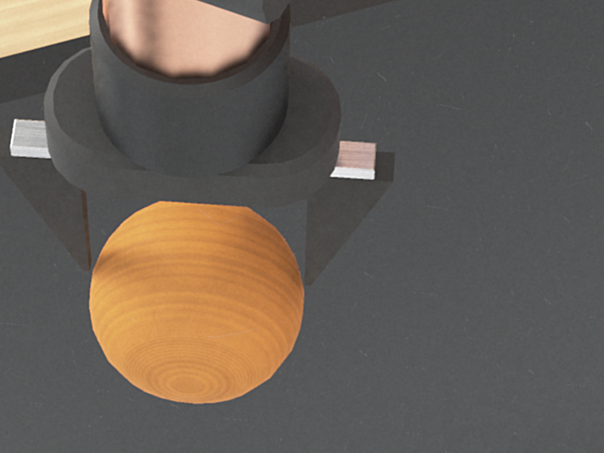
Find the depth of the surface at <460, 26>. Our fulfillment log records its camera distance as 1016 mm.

1016 mm.

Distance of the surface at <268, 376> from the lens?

934 mm.

